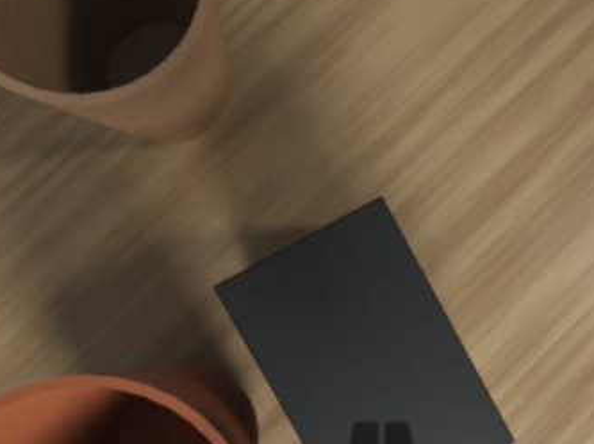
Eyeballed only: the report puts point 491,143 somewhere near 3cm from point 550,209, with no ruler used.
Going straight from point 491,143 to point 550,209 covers 4.2cm.
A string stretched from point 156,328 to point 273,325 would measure 9.7cm.
